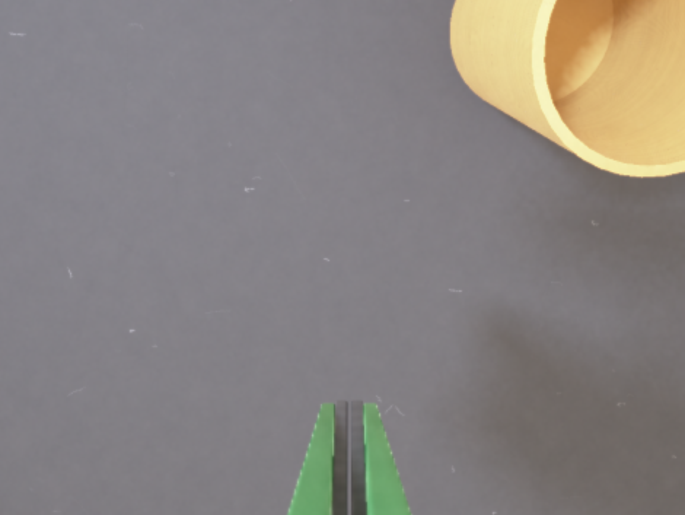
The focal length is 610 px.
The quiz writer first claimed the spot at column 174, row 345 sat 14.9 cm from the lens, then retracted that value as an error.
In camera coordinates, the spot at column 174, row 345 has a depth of 29.7 cm.
